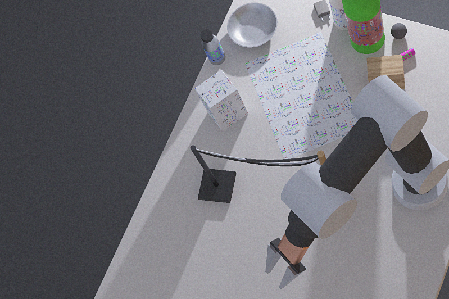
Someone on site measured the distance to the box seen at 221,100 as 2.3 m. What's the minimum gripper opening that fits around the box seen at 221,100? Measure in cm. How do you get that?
Depth ≈ 230.0 cm (as stated)
Opposite edges: (206, 111), (236, 90)
Apparent size = sqrt((236 - 206)^2 + (111 - 90)^2) = 37 px
Focal length ≈ 970 px
Real size = depth * apparent size / focal length = 230.0 * 37 / 970 = 8.8 cm
